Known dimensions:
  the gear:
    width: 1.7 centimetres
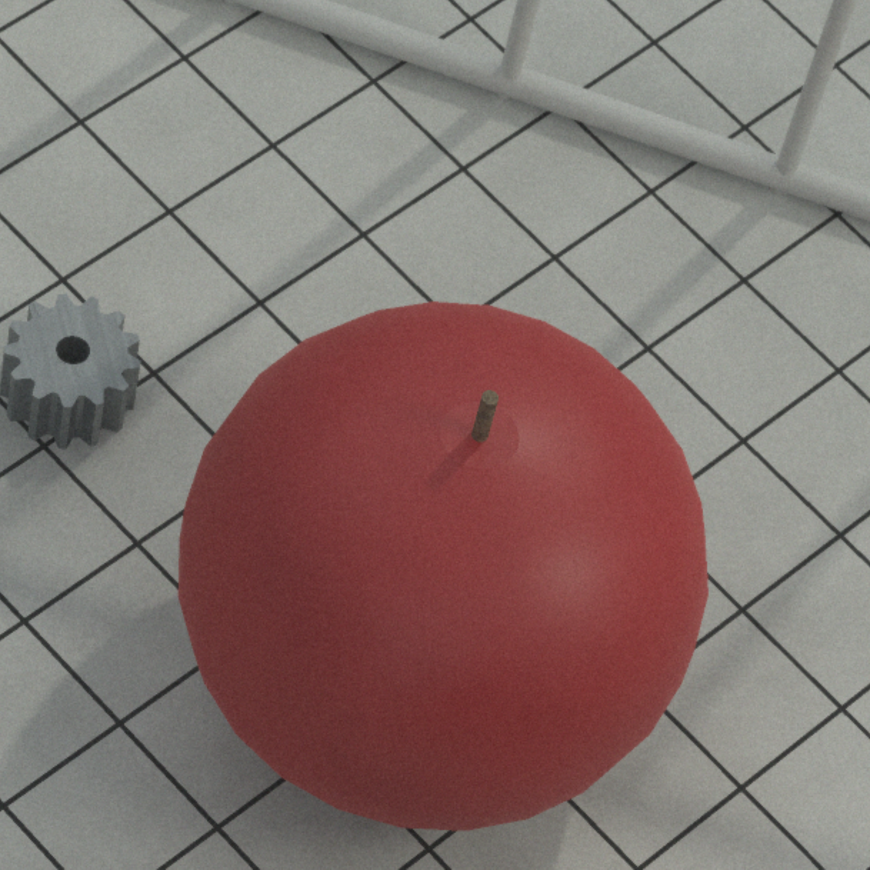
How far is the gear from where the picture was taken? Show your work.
Actual span = 1.7 cm (given)
Opposite edges: (3, 364), (138, 379)
Apparent span = sqrt((138 - 3)^2 + (379 - 364)^2) = 136 px
Focal length: about 4270 px
Distance = focal length * actual span / apparent span = 4270 * 1.7 / 136 = 53.4 cm
